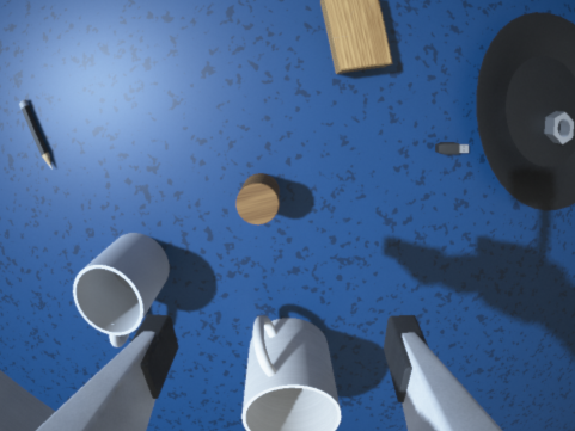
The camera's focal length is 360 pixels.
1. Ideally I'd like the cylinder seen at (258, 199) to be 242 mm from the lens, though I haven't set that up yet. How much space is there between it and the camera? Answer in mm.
296
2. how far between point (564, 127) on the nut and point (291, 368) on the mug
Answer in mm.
394
